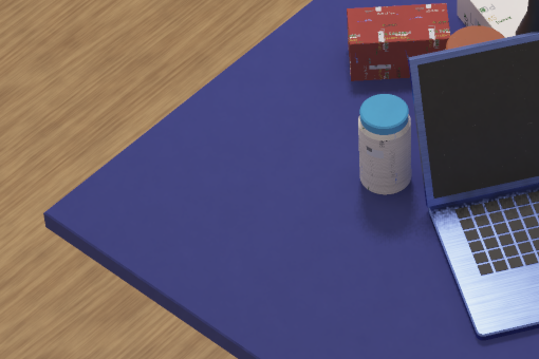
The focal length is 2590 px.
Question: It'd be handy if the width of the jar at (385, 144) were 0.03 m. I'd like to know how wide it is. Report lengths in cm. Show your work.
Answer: Distance ~ 316.1 cm
Endpoints: (359, 144), (410, 144)
Size in pixels = 410 - 359 = 51 px
True size = distance * size in pixels / focal length = 316.1 * 51 / 2590 = 6.2 cm
